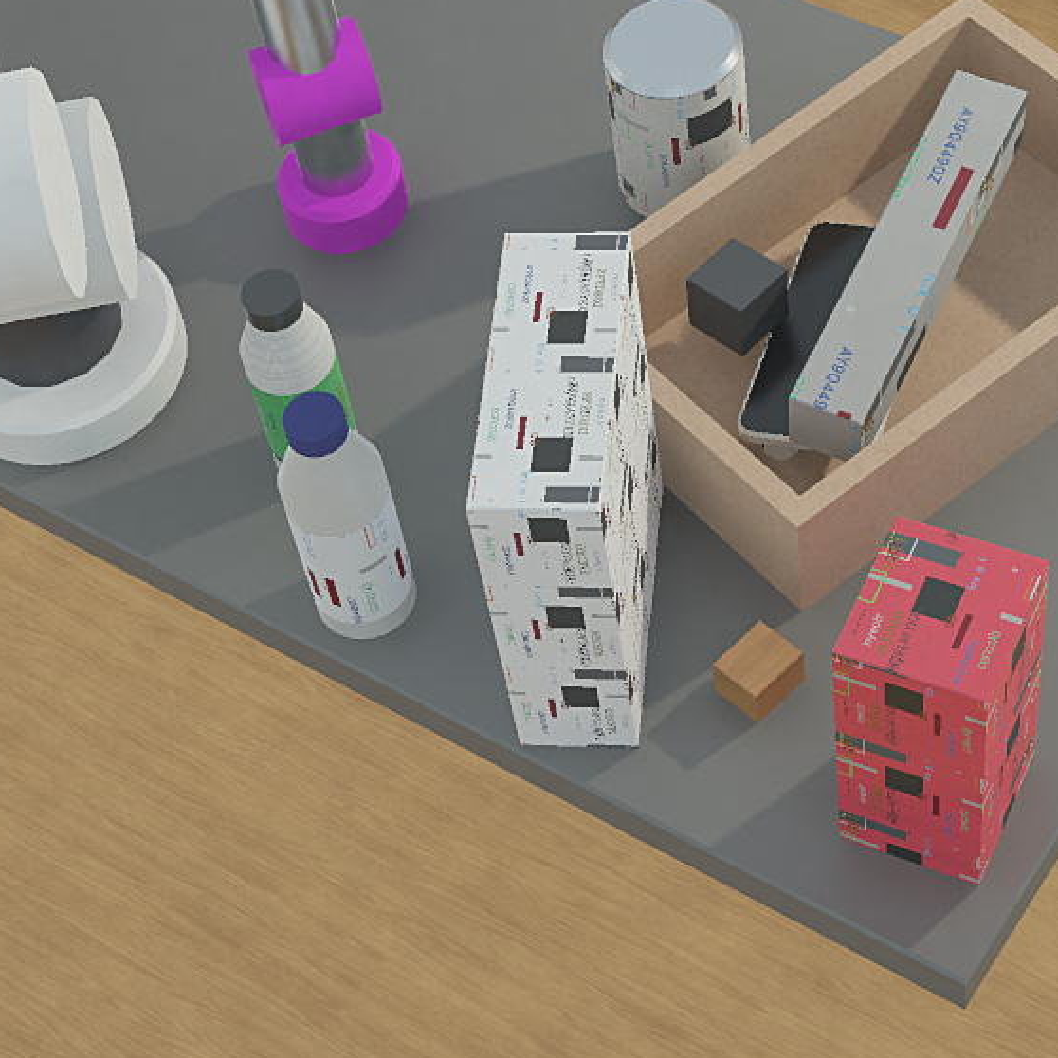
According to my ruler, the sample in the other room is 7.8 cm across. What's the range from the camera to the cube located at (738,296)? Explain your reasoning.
True size ≈ 5.0 cm
Endpoints: (702, 331), (772, 261)
Apparent size = √((772 - 702)² + (331 - 261)²) = 99 px
Focal length ≈ 2750 px
Depth = focal length · true size / apparent size = 2750 · 5.0 / 99 = 138.9 cm
